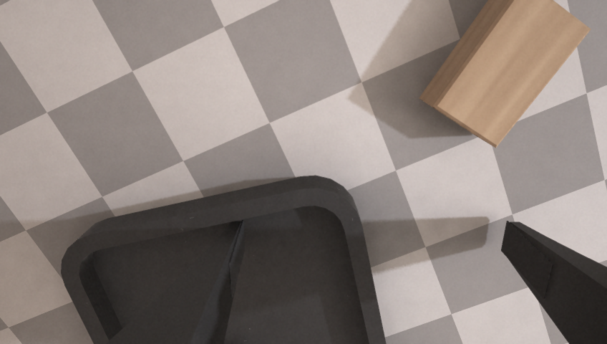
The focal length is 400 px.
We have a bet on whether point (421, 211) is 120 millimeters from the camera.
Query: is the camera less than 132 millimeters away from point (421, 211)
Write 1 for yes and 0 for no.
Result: 0
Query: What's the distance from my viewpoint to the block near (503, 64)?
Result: about 127 millimeters
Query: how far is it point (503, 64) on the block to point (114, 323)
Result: about 182 millimeters
